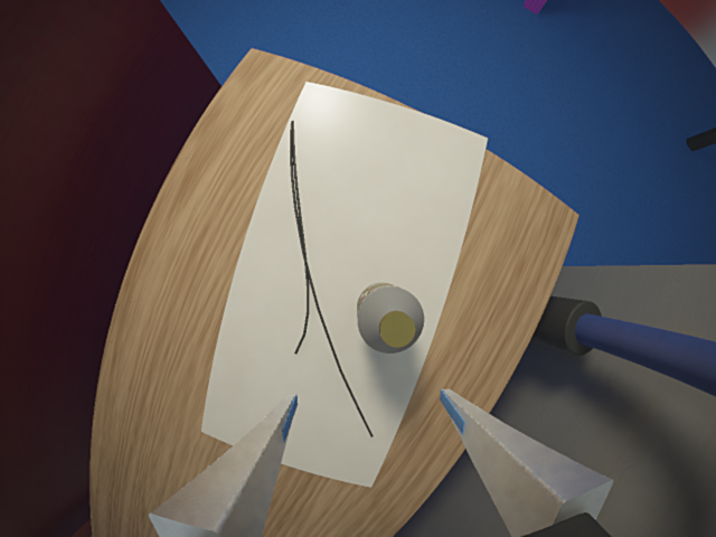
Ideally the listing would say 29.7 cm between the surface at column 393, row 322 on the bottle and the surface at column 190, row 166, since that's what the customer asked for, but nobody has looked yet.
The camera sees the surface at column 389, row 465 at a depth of 40.6 cm.
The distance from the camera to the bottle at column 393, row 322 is 25.1 cm.
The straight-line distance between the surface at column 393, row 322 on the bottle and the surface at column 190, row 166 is 38.3 cm.
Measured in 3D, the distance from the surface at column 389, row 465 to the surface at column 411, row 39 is 164.4 cm.
